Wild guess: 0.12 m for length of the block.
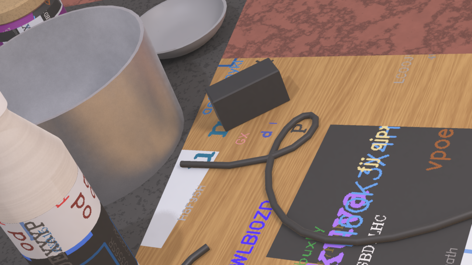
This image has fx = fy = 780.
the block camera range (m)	0.635
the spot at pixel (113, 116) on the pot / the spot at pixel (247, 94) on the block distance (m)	0.114
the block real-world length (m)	0.062
